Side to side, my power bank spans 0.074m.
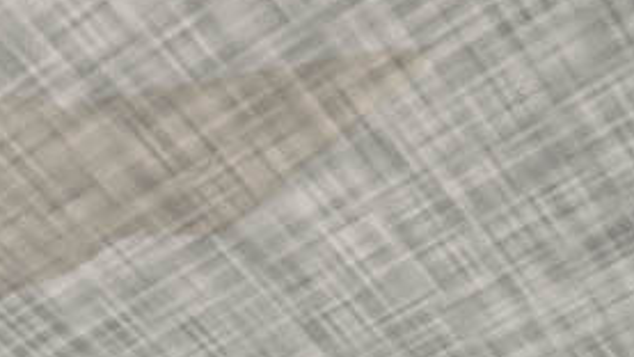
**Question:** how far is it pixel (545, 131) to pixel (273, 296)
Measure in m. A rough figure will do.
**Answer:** 0.07m

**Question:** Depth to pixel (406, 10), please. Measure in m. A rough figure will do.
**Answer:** 0.18m

